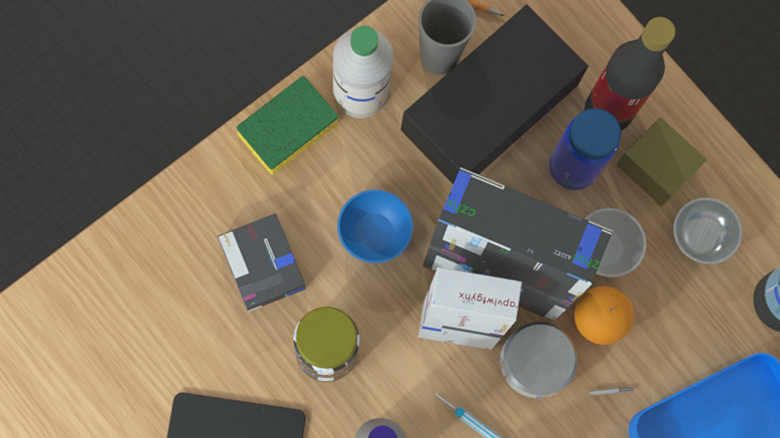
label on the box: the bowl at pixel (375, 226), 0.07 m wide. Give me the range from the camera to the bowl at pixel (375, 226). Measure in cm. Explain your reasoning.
Physical size ≈ 7.0 cm (from the question)
Edges: (348, 199), (401, 252)
Size in the image = sqrt((401 - 348)^2 + (252 - 199)^2) = 75 px
Focal length ≈ 1220 px
Distance from the camera = focal length * physical size / size in the image = 1220 * 7.0 / 75 = 113.9 cm
